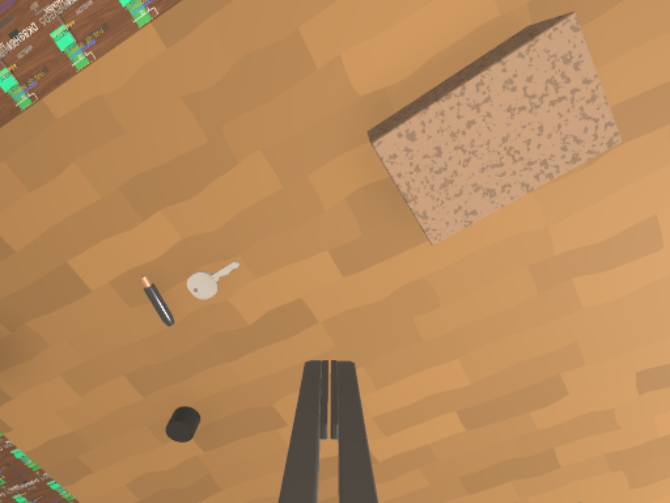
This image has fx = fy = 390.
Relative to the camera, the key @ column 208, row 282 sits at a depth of 13.6 inches.
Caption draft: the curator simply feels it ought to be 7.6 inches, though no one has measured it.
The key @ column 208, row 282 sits 13.6 inches from the camera.
